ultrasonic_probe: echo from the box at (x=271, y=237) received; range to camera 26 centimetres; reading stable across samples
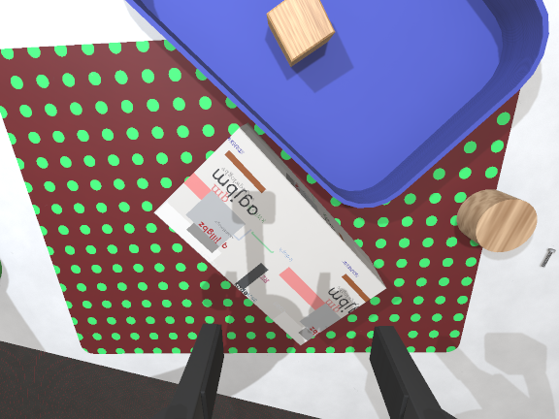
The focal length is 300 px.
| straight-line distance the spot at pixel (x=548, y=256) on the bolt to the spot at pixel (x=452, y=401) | 23.6 centimetres |
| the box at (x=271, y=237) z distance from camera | 26 centimetres |
